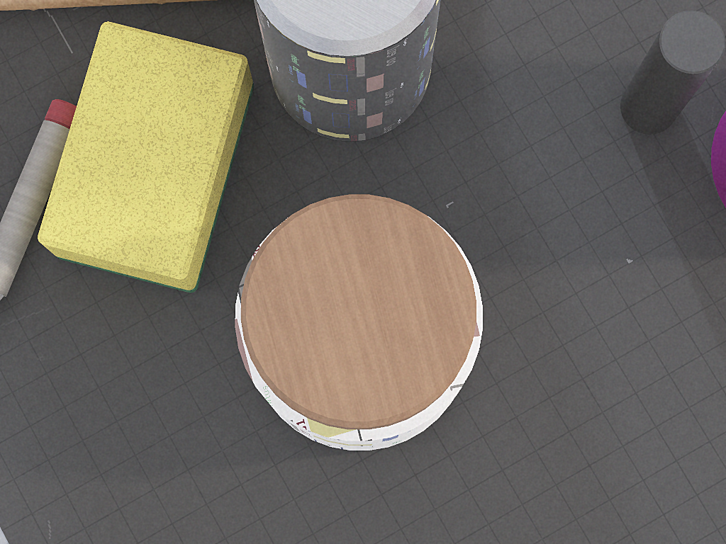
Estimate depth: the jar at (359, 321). It's roughly 510 mm from the lens.
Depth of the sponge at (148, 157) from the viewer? Around 578 mm.
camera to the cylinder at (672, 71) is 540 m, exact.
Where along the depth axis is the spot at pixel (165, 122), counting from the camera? 580 mm.
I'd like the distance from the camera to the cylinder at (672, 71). I think there's been a mix-up: it looks like 537 mm, not 540 m.
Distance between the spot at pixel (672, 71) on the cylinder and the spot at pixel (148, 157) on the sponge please My estimate is 199 mm.
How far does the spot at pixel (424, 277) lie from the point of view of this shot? It's roughly 512 mm from the lens.
